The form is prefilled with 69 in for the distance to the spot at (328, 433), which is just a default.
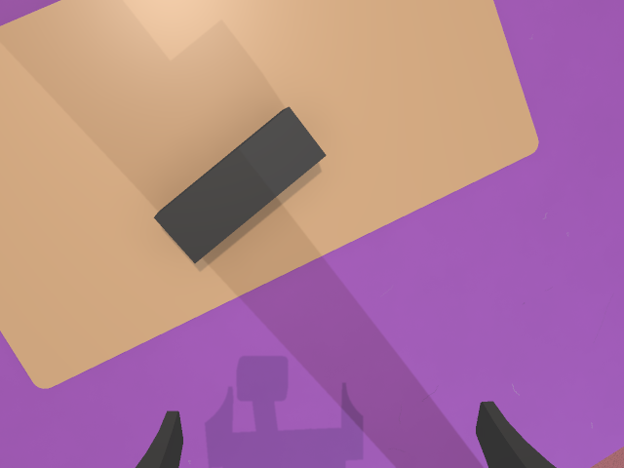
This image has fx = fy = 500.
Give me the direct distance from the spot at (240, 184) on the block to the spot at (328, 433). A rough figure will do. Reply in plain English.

Straight-line distance, the spot at (240, 184) on the block to the spot at (328, 433): 9 in.

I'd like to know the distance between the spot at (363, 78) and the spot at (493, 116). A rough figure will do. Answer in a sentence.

The direct distance between the spot at (363, 78) and the spot at (493, 116) works out to 4 in.

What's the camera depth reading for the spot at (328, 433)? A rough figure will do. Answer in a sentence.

The distance from the camera to the spot at (328, 433) is 17 in.

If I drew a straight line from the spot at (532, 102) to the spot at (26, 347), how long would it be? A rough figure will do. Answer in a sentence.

The distance from the spot at (532, 102) to the spot at (26, 347) is 17 in.

